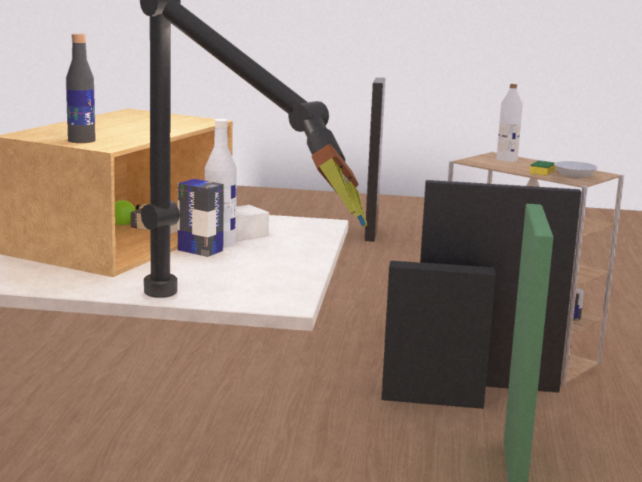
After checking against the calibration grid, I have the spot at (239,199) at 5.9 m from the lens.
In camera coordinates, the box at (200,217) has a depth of 2.1 m.
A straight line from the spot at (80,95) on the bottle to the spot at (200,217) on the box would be 0.3 m long.
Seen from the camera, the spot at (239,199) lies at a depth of 5.9 m.
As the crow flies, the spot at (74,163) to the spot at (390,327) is 1.6 m.
